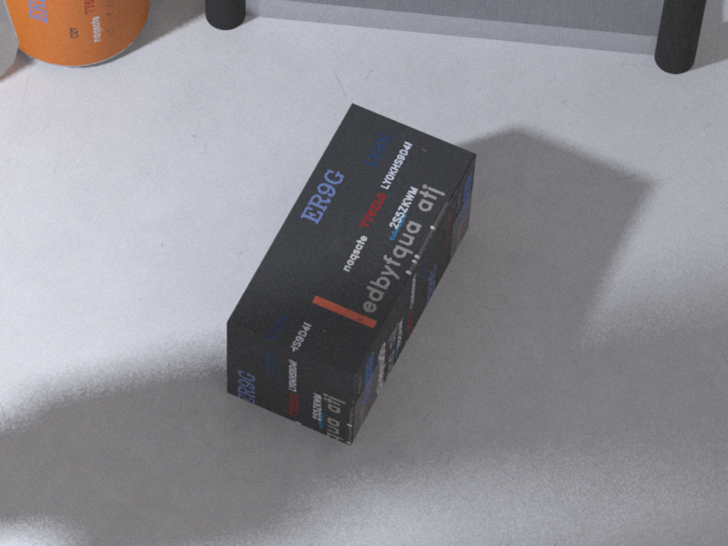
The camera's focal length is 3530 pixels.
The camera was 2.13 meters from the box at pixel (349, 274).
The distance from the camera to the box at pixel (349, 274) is 2.13 meters.
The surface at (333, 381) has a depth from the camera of 2.11 meters.
